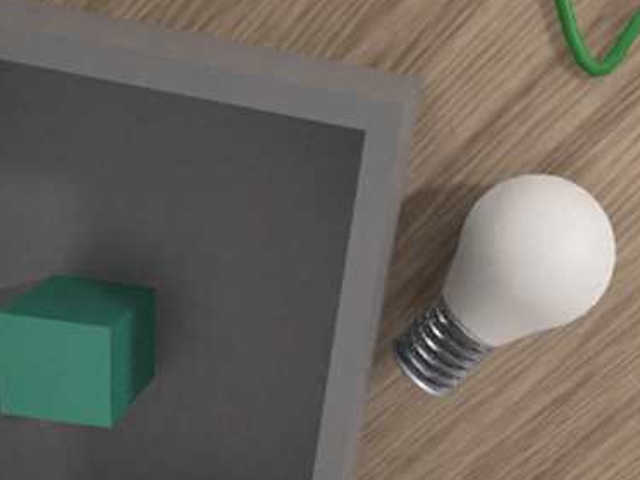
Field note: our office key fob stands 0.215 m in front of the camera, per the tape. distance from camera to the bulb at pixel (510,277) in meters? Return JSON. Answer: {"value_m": 0.206}
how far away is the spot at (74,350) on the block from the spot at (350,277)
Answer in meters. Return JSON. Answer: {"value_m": 0.107}
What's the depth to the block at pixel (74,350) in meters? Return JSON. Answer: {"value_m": 0.248}
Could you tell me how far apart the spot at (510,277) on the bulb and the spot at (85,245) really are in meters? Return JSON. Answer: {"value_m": 0.152}
